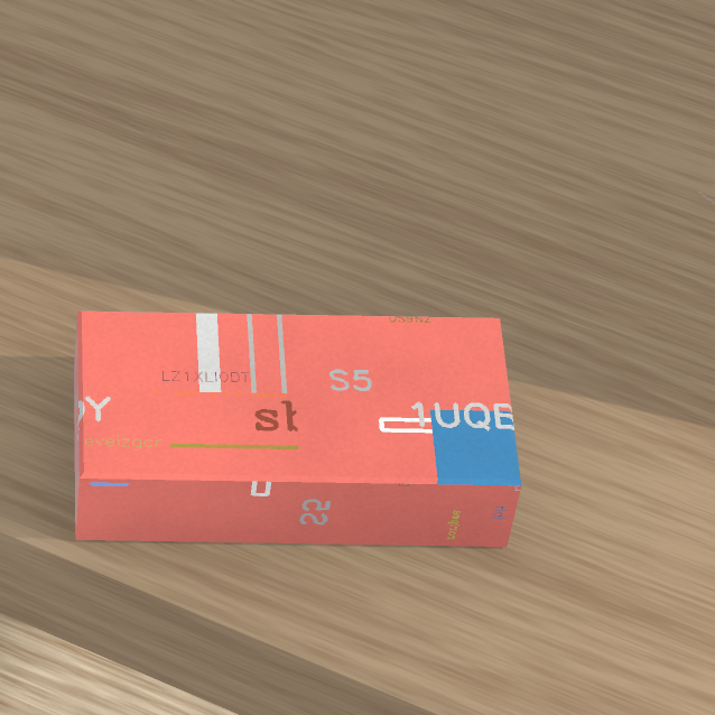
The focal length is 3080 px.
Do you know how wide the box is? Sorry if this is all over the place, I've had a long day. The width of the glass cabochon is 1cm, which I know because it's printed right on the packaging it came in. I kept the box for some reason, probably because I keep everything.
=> 4.4cm.
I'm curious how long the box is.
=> 8.1cm.
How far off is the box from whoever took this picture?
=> 56.6cm.
